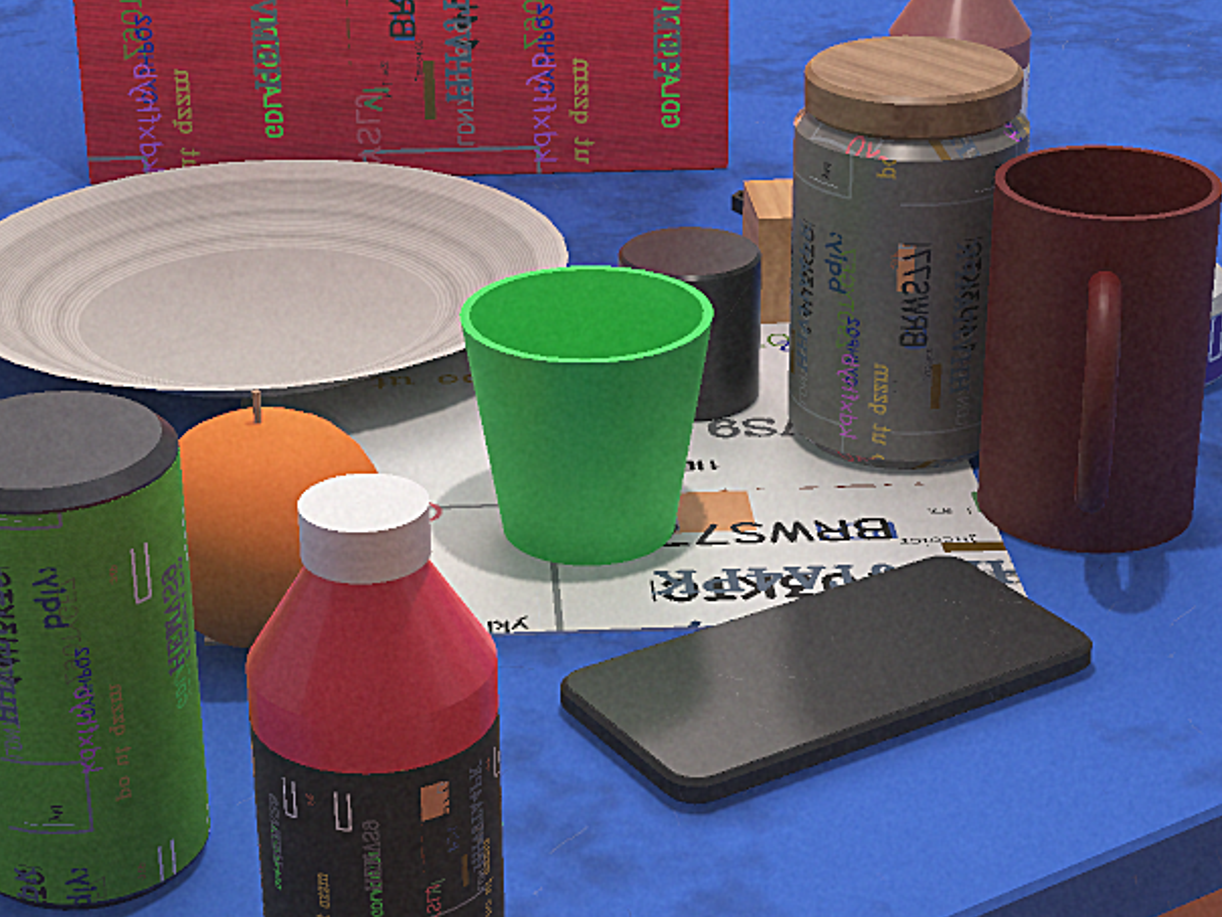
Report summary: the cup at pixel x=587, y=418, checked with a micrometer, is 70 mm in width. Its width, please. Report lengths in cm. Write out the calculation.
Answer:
Real span ~ 7.0 cm (given)
No estimate is needed, so the answer is 7.0 cm.
